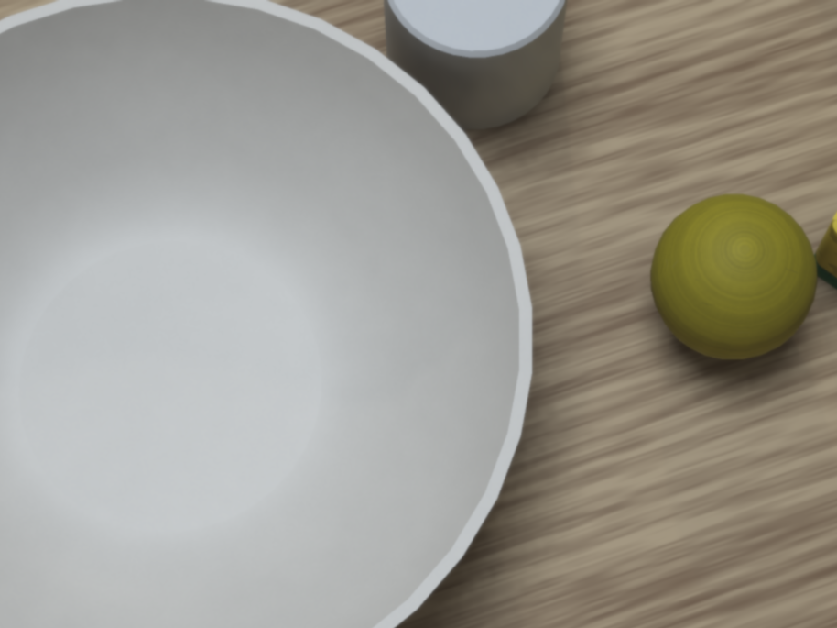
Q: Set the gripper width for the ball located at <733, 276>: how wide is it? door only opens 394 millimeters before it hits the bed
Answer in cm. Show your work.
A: Depth ≈ 49.4 cm
Opposite edges: (650, 276), (816, 276)
Size in the image = 816 - 650 = 166 px
Focal length ≈ 2070 px
Physical size = depth × size in the image / focal length = 49.4 × 166 / 2070 = 4.0 cm
